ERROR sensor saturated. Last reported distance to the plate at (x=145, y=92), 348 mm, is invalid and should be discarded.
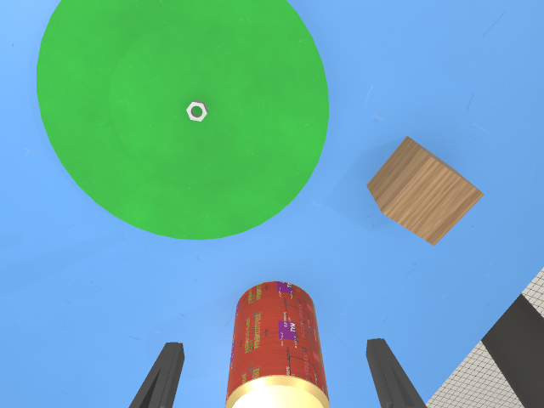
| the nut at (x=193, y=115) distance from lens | 279 mm |
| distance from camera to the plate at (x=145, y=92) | 276 mm |
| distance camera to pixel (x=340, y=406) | 429 mm |
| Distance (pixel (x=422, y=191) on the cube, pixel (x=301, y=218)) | 101 mm |
